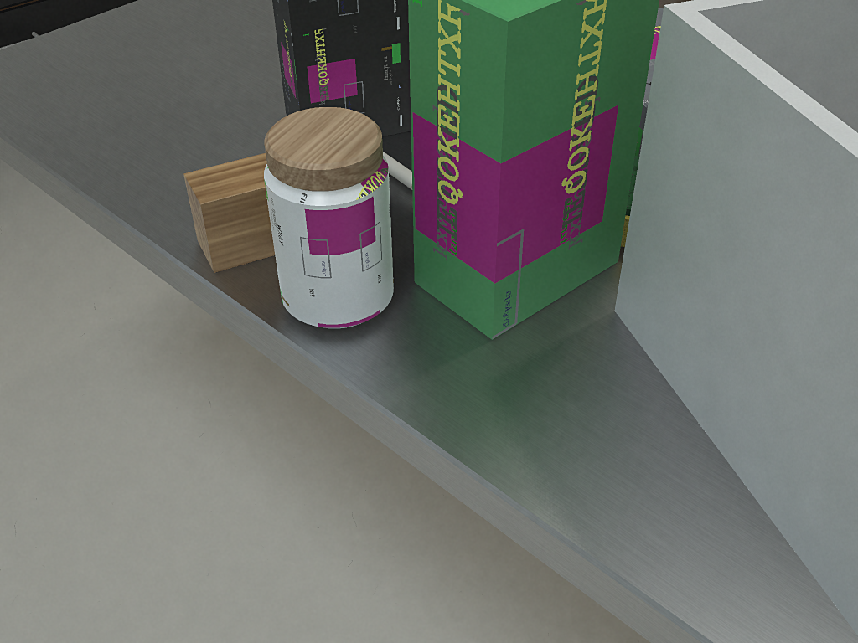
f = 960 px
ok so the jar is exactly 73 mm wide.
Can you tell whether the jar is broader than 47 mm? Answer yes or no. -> Yes.
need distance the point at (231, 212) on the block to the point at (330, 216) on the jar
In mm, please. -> 118 mm.
